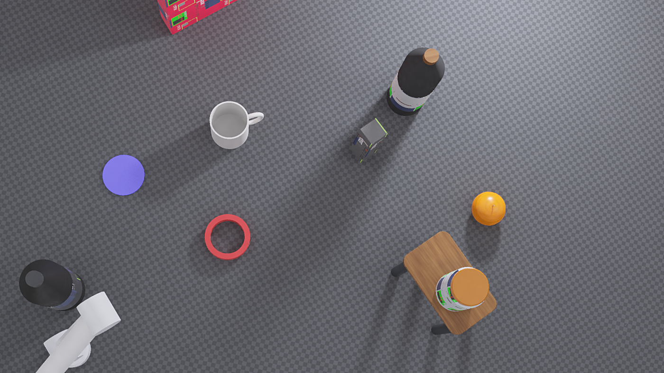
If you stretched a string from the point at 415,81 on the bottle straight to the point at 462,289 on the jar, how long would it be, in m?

0.45 meters

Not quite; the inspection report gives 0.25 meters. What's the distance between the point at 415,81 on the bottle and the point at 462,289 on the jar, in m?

0.25 meters

